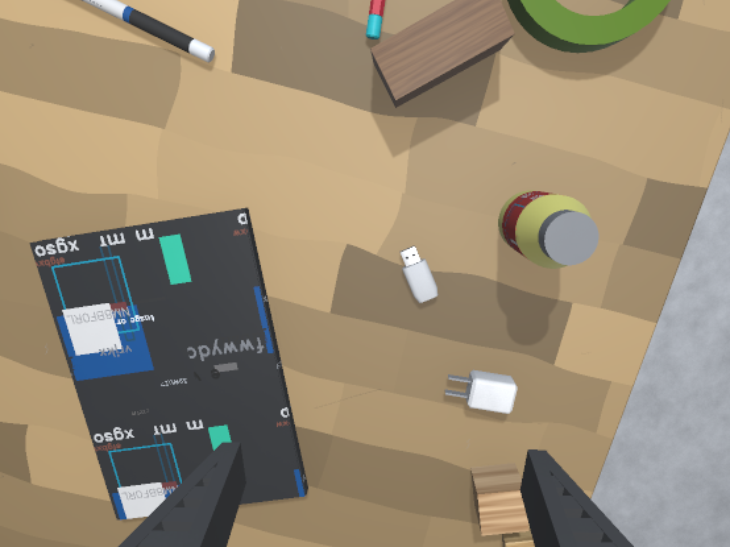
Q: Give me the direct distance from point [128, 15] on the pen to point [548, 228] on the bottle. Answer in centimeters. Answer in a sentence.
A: That's roughly 30.5cm.
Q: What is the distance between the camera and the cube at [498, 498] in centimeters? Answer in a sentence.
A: I'd estimate 38.2cm.
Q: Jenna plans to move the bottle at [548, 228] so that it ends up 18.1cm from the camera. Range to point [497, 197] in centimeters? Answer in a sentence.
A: It's 37.3cm away.
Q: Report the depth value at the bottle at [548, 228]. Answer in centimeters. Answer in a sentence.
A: Its depth is about 28.4cm.
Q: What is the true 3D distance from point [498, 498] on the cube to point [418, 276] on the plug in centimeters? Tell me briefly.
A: Roughly 18cm in a straight line.
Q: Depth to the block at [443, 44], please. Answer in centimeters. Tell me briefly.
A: Somewhere near 31.4cm.
